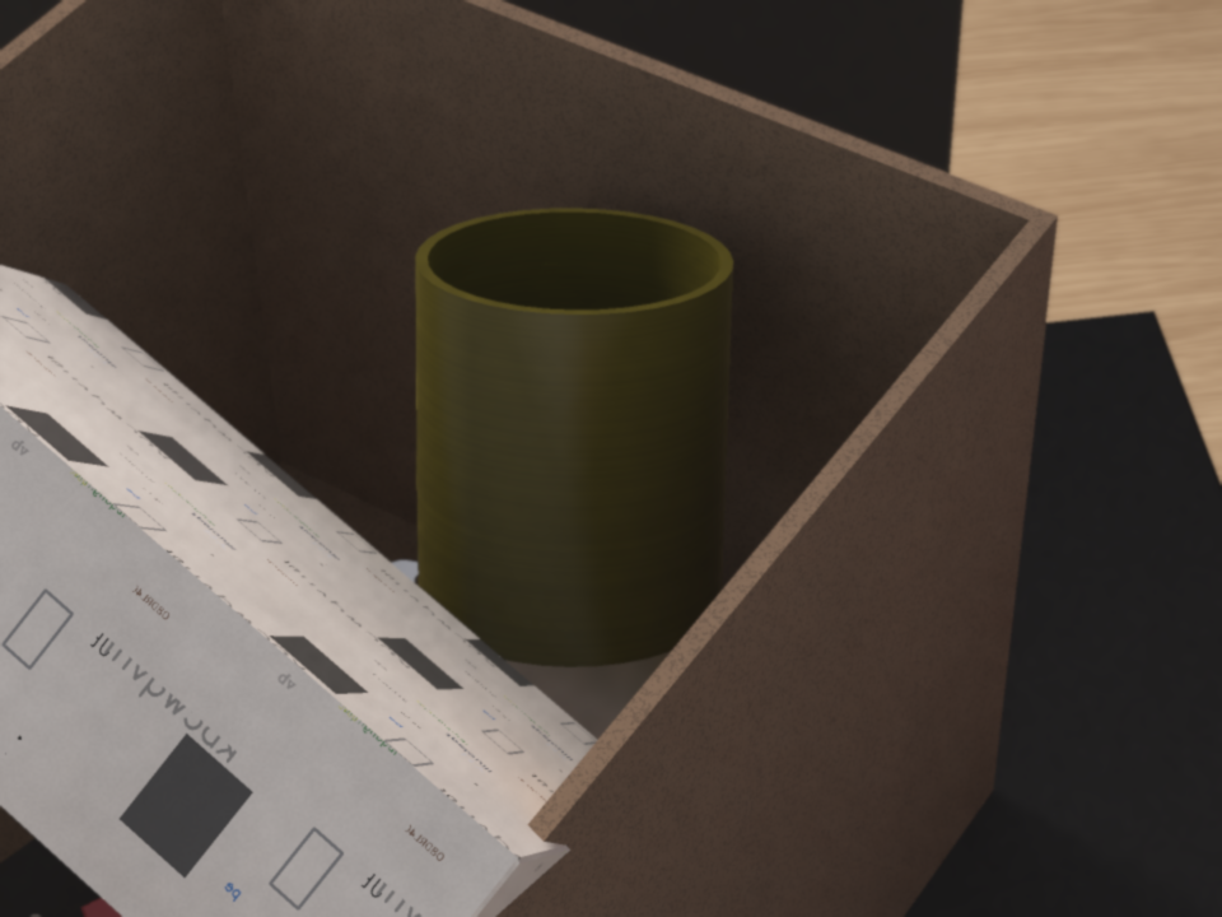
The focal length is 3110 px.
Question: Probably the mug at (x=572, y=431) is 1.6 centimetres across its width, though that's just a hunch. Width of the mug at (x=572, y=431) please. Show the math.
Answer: Depth ≈ 77.1 cm
Opposite edges: (416, 437), (726, 437)
Span in the image = 726 − 416 = 310 px
Physical span = depth × span in the image ÷ focal length = 77.1 × 310 ÷ 3110 = 7.7 cm
